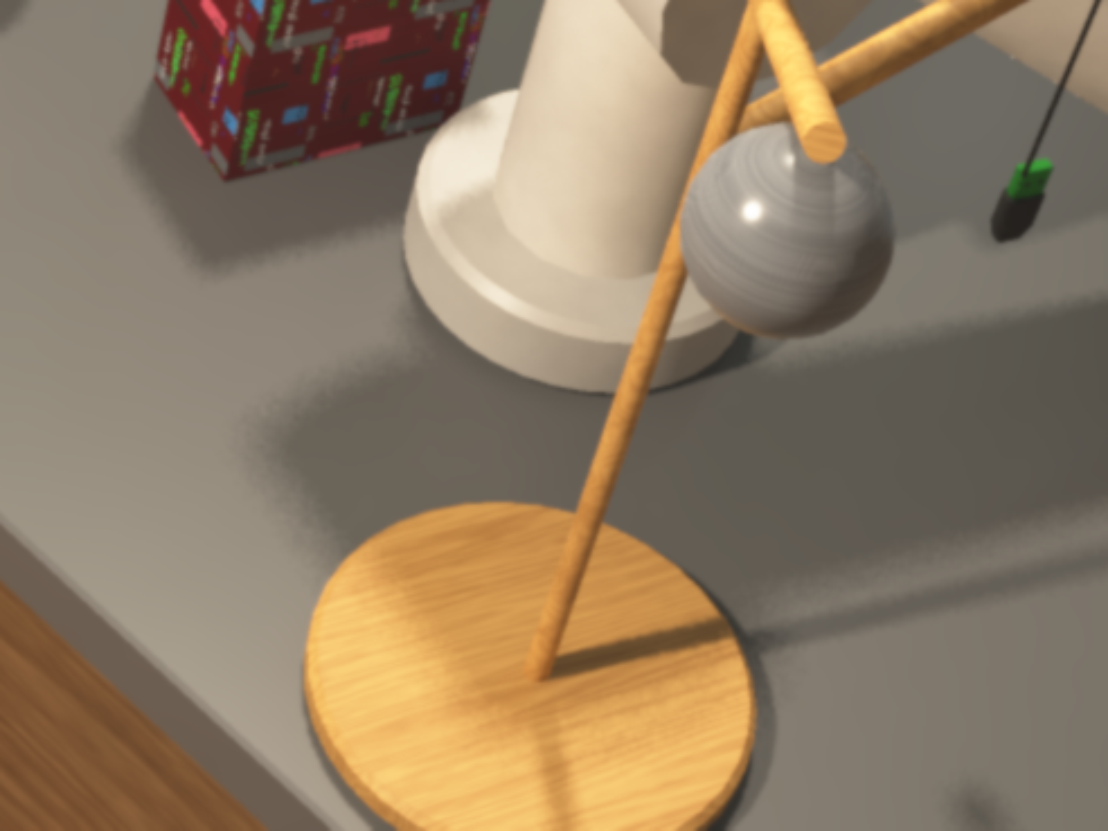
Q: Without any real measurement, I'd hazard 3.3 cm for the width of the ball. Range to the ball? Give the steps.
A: Real size ≈ 5.5 cm
Edge pixels: (685, 201), (888, 266)
Apparent size = √((888 - 685)² + (266 - 201)²) = 213 px
Focal length ≈ 3840 px
Depth = focal length × real size / apparent size = 3840 × 5.5 / 213 = 99.2 cm
